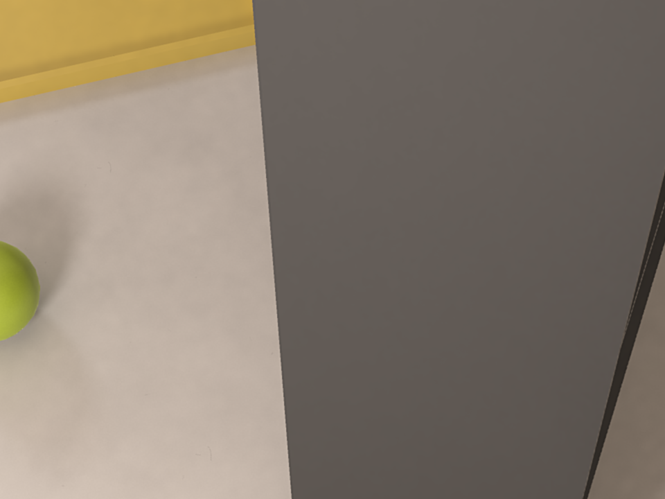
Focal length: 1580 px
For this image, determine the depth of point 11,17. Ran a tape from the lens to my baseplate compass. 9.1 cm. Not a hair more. Around 116.7 cm
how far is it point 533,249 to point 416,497 Around 24.6 cm
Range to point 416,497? Around 82.7 cm
